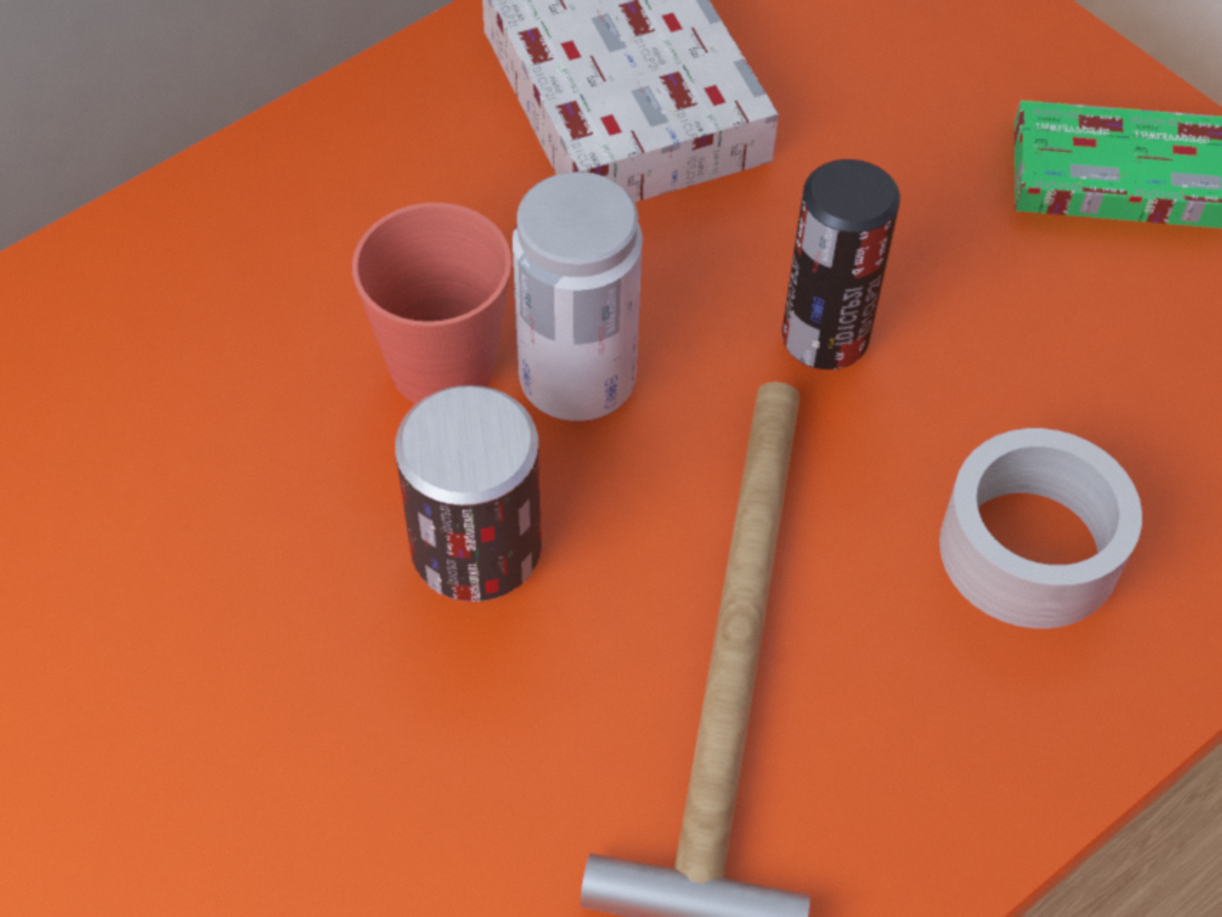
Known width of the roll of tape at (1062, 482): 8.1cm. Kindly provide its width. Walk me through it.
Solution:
Actual size = 8.1 cm (given)
No estimate is needed, so the answer is 8.1 cm.
